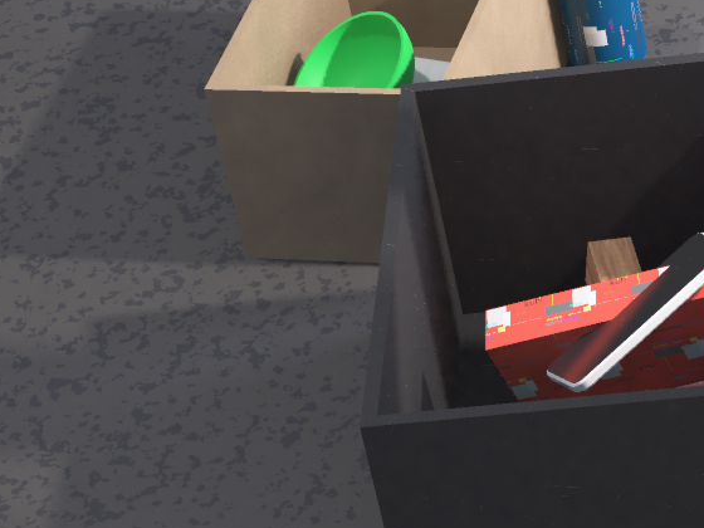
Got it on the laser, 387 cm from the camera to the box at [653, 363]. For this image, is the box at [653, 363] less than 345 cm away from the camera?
No
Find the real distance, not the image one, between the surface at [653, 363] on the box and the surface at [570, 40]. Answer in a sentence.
Taking depth into account, the surface at [653, 363] on the box and the surface at [570, 40] are 74 cm apart.
